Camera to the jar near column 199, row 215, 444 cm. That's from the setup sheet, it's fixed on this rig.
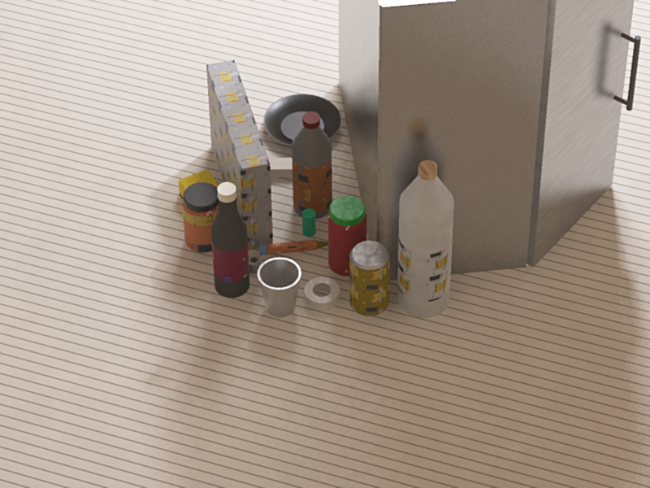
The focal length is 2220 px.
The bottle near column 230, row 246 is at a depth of 433 cm.
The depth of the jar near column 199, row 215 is 444 cm.
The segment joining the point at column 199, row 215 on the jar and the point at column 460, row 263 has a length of 53 cm.
